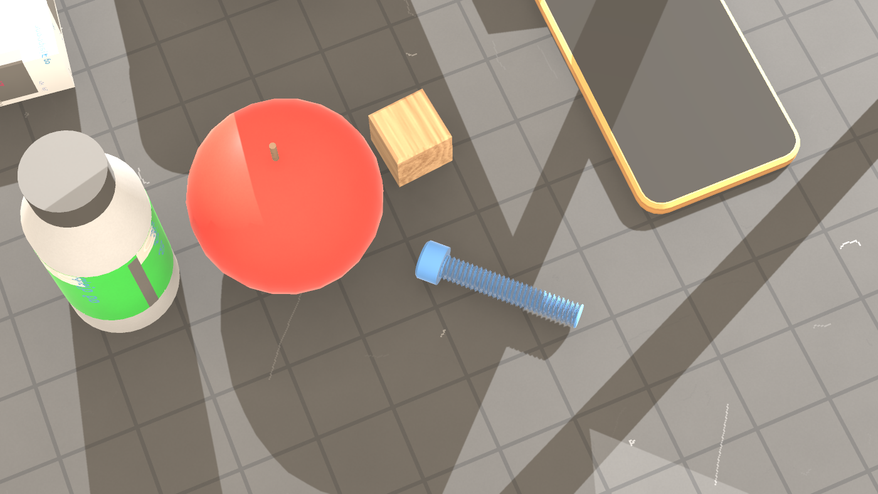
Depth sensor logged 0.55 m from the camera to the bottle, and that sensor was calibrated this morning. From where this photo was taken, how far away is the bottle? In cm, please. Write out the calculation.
Depth = 55.0 cm (as stated)
There's nothing to calculate: the depth is 55.0 cm.
